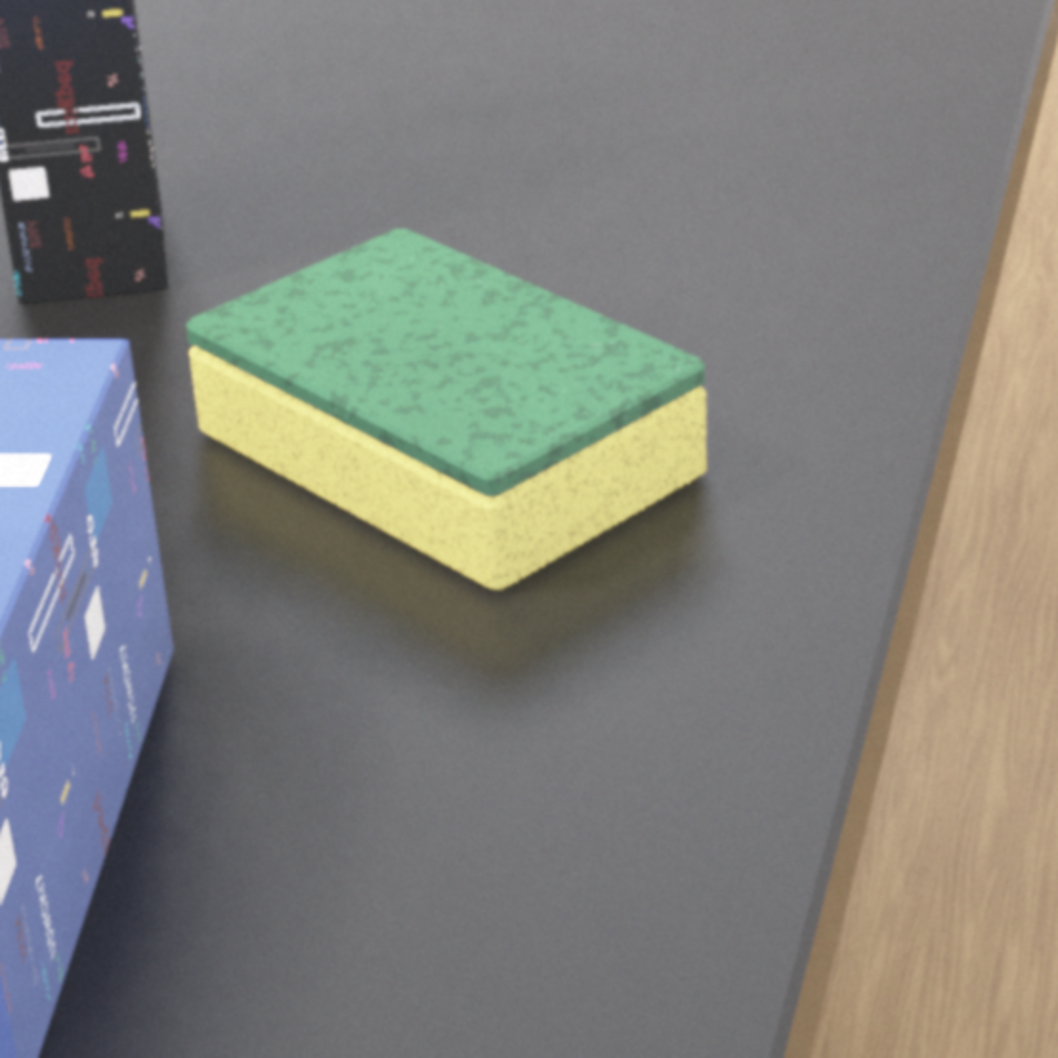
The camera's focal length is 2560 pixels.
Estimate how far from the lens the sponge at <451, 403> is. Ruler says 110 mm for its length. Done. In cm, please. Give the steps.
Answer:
True size ≈ 11.0 cm (from the question)
Edge pixels: (220, 307), (655, 499)
Apparent size = √((655 − 220)² + (499 − 307)²) = 475 px
Depth = focal length × true size / apparent size = 2560 × 11.0 / 475 = 59.3 cm
